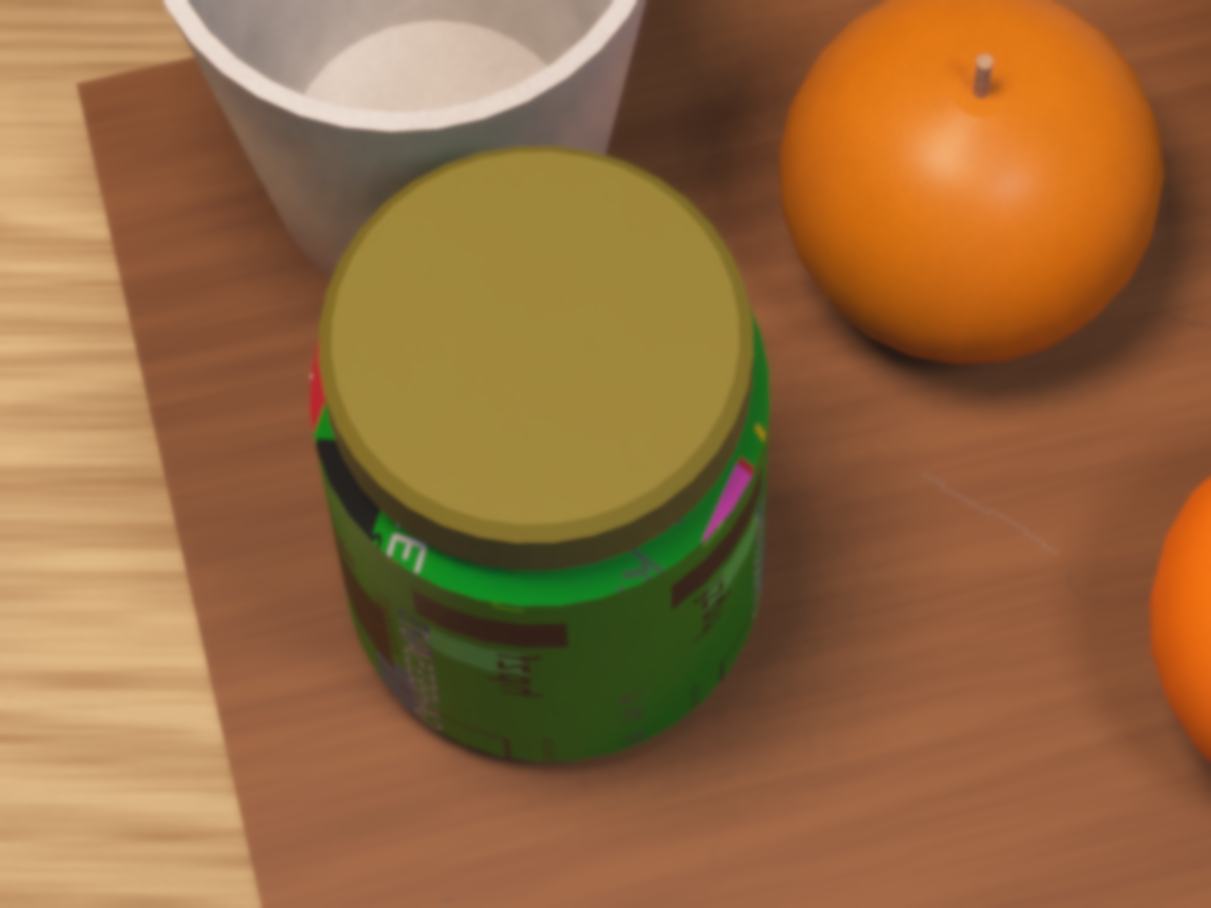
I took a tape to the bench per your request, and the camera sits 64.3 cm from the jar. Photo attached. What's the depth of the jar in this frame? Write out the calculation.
Distance from the camera = 64.3 cm (from the question)
So the depth is 64.3 cm.
